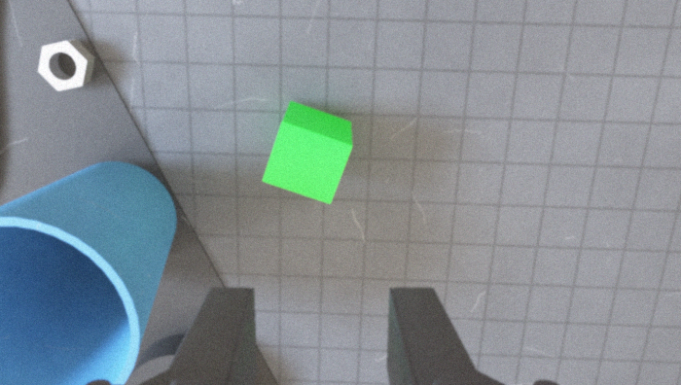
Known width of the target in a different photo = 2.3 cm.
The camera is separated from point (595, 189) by 30.2 cm.
